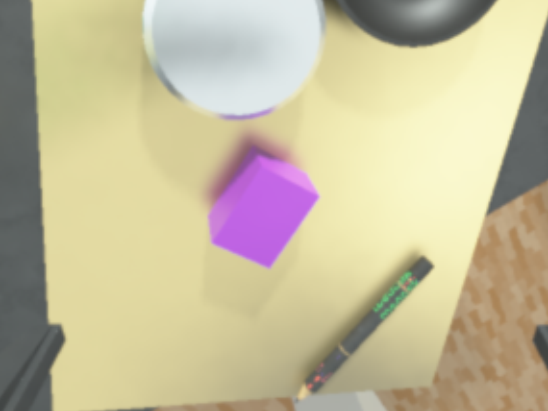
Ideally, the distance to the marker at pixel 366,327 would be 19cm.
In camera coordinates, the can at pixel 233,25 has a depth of 22.1cm.
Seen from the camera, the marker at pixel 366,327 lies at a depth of 35.6cm.
